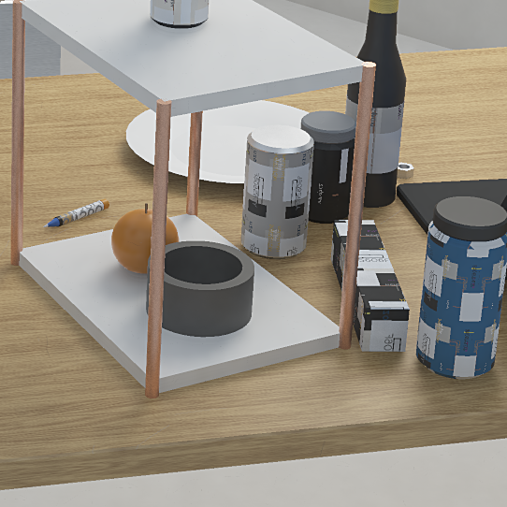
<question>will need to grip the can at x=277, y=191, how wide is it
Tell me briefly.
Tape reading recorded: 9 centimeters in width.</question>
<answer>For the can at x=277, y=191, the width is 9 centimeters.</answer>
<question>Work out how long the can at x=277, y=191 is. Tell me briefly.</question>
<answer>The true length of the can at x=277, y=191, not its pixel size, is 18 centimeters.</answer>
